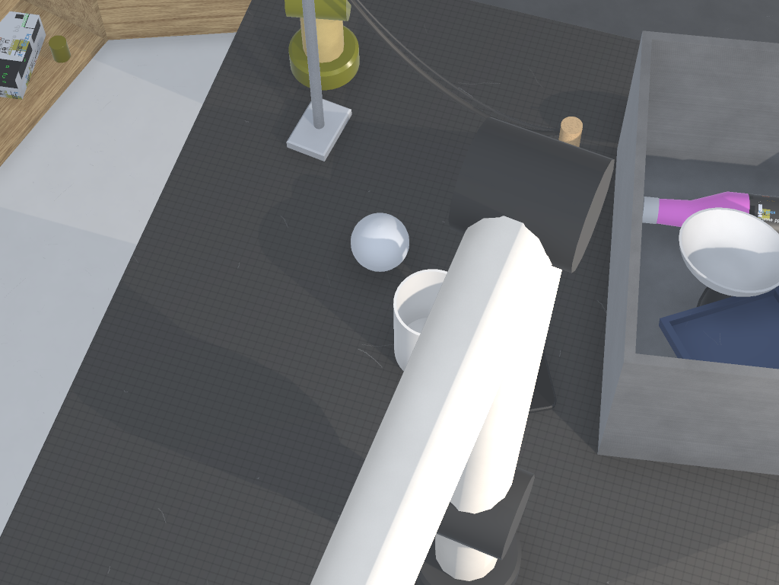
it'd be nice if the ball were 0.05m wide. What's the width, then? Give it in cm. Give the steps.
Distance from the camera ≈ 165.5 cm
Opposite edges: (353, 229), (405, 255)
Apparent size = √((405 - 353)² + (255 - 229)²) = 58 px
Focal length ≈ 1470 px
True size = distance from the camera · apparent size / focal length = 165.5 · 58 / 1470 = 6.5 cm
